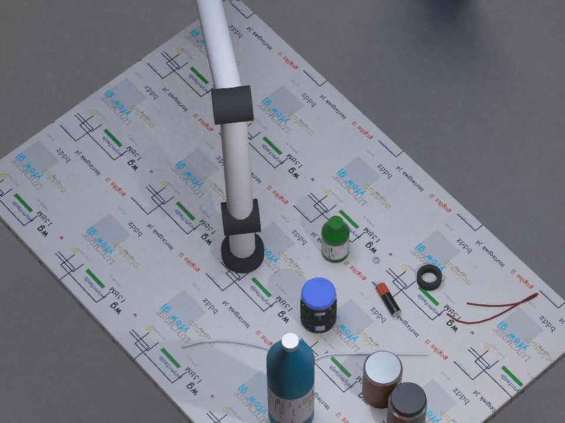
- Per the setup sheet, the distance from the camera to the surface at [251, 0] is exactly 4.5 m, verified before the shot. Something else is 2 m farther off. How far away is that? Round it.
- 6.5 m
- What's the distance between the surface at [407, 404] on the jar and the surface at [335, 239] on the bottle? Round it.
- about 0.3 m
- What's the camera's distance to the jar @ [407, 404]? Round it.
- about 3.1 m
